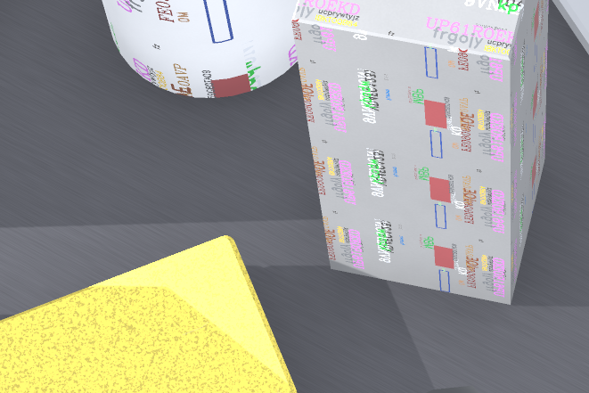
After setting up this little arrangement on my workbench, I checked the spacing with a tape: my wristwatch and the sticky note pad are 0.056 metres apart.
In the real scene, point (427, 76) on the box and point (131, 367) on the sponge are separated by 0.185 metres, point to point.
